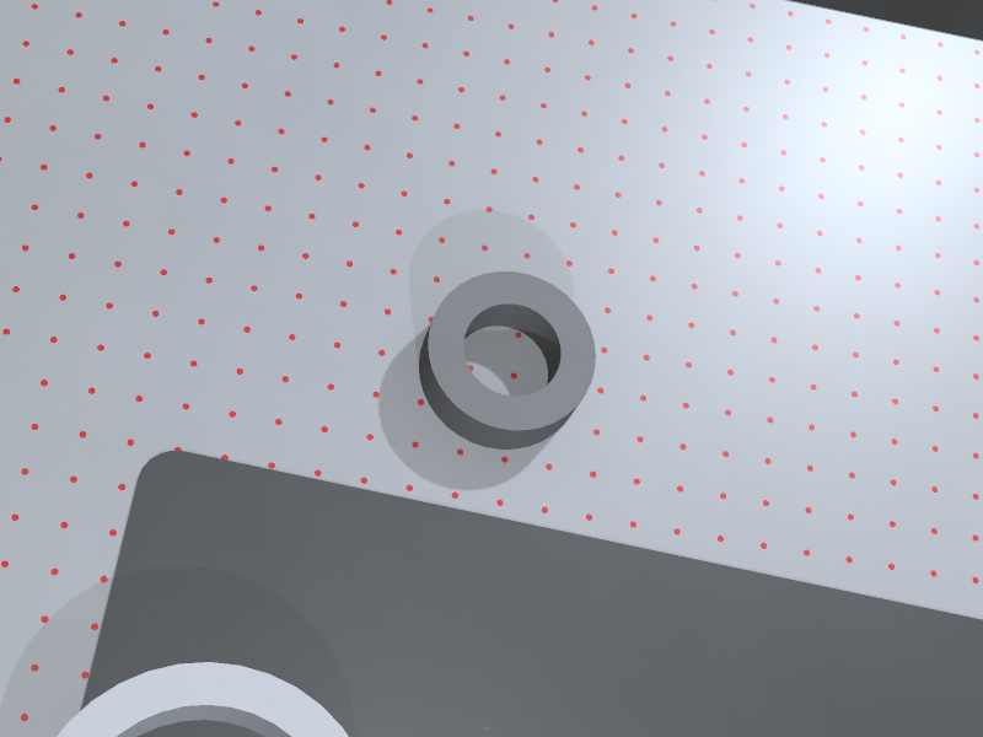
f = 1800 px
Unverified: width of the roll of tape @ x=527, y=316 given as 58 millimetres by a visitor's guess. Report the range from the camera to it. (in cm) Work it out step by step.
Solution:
Physical size ≈ 5.4 cm
Endpoints: (431, 322), (582, 398)
Size in the image = sqrt((582 - 431)^2 + (398 - 322)^2) = 169 px
Depth = focal length * physical size / size in the image = 1800 * 5.4 / 169 = 57.5 cm
